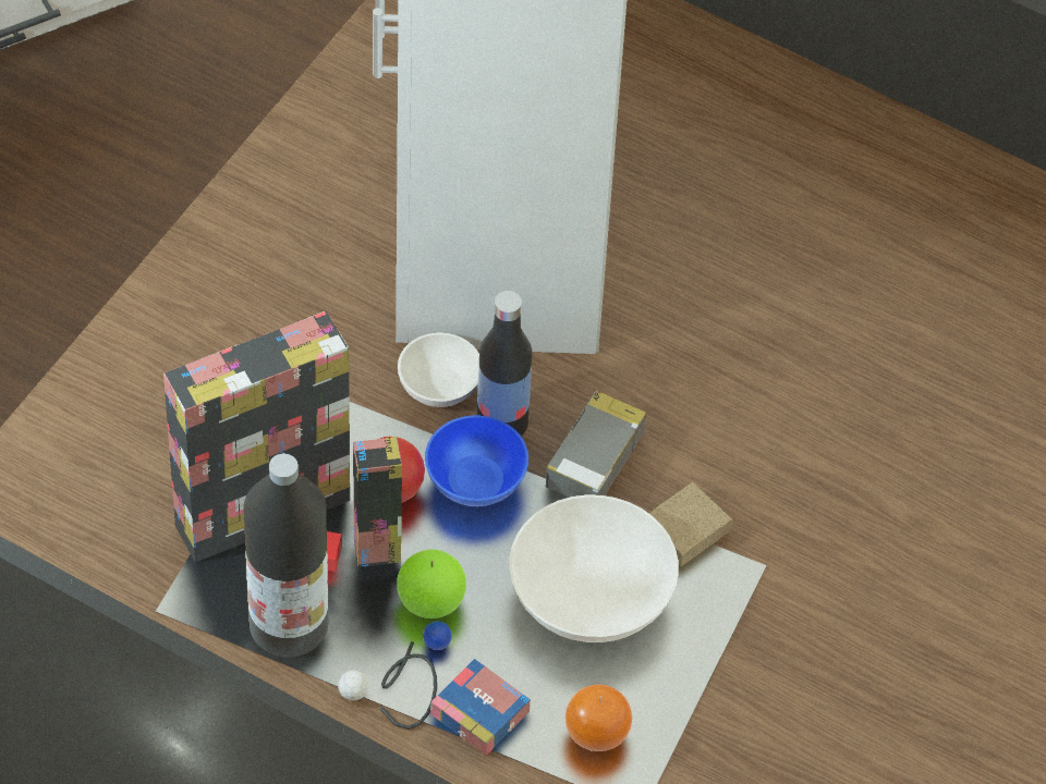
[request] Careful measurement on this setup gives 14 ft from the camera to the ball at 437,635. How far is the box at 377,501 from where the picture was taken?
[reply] around 13.9 ft
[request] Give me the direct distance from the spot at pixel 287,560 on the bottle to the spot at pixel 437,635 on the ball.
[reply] around 0.8 ft
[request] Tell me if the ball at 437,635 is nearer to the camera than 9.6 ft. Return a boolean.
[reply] false
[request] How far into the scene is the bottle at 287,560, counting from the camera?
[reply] around 13.5 ft
